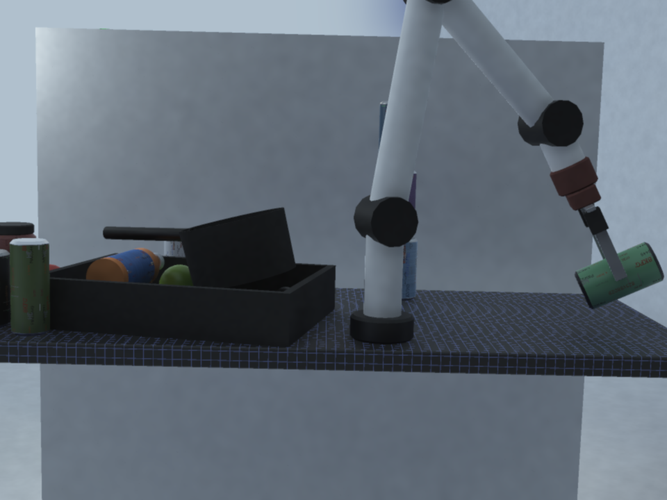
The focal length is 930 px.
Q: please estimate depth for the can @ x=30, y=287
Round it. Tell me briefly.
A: Maybe 1.3 m.
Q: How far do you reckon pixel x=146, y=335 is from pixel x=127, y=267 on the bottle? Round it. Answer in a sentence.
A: That's roughly 0.1 m.
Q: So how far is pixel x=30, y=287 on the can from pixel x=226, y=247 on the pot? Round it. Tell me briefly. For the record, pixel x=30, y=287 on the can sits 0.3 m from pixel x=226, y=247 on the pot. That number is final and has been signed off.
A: 0.3 m, going by the figure you gave.
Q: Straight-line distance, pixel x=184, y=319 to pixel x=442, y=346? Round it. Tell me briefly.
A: Straight line: 0.4 m.
